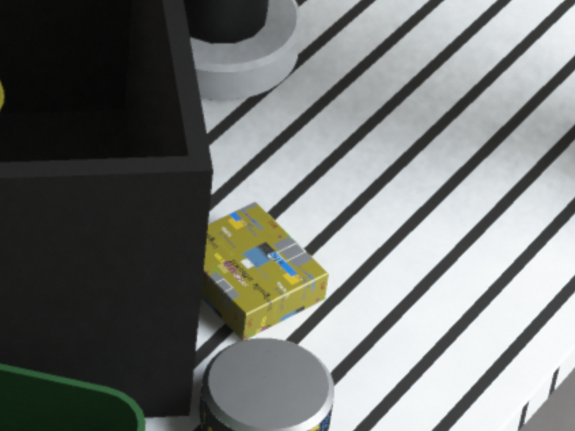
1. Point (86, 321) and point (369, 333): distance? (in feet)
Somewhere around 0.7 ft.
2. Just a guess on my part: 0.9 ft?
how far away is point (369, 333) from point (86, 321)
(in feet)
~0.7 ft
